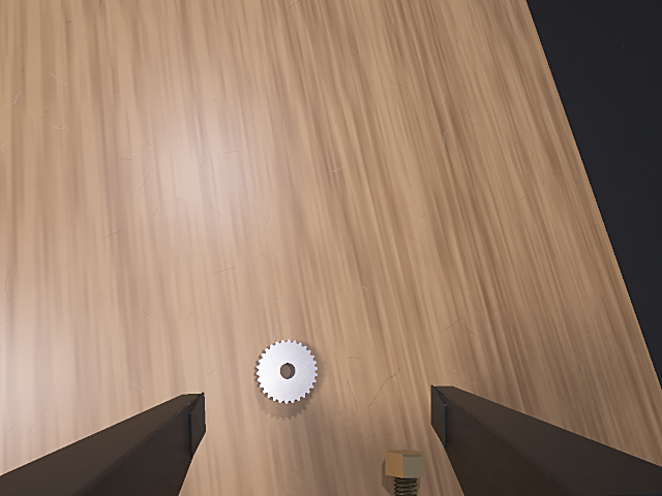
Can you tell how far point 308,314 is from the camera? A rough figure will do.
Around 0.25 metres

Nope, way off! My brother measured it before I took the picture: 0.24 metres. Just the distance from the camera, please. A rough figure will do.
0.24 metres

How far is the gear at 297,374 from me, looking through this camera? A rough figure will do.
Around 0.22 metres

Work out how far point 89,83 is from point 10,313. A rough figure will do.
Around 0.13 metres

